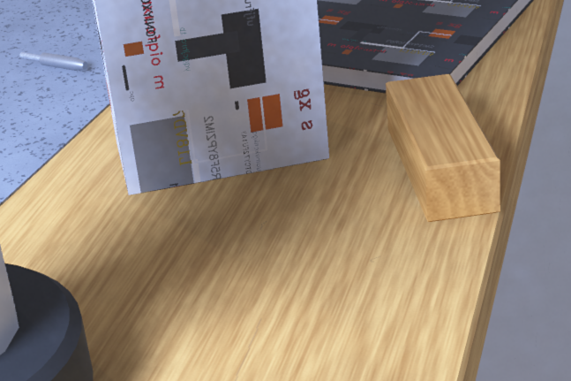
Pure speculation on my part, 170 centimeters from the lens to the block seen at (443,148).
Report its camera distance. 57.3 centimeters.
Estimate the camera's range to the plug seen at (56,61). 76.1 centimeters, roughly.
